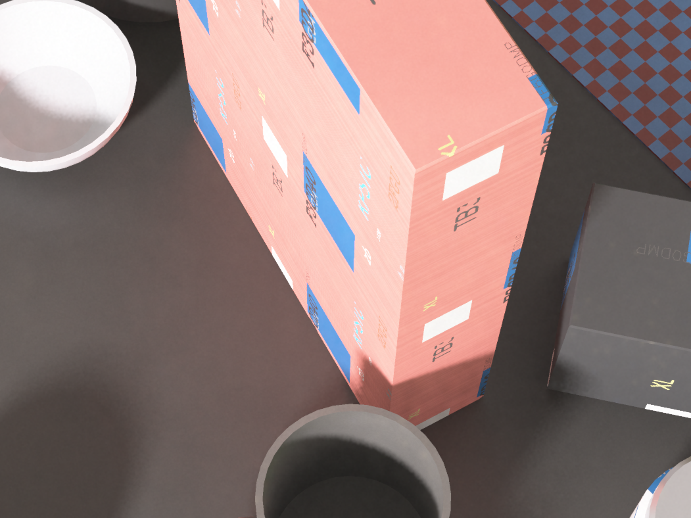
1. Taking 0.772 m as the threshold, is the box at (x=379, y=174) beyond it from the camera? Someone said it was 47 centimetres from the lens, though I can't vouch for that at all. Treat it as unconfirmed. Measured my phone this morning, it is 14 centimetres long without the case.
No
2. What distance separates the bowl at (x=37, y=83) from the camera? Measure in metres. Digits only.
0.828
